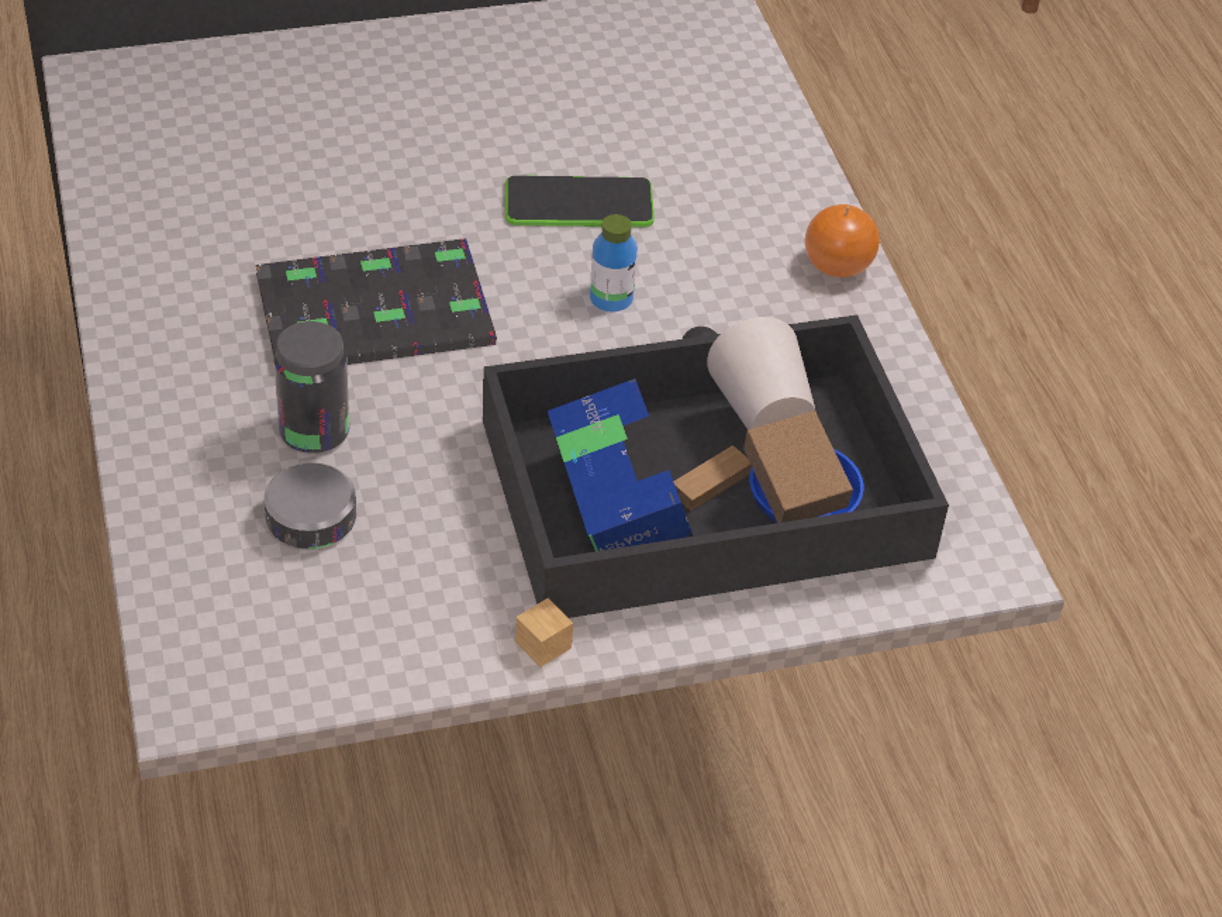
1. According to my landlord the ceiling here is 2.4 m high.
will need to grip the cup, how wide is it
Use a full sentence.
For the cup, the width is 0.08 m.
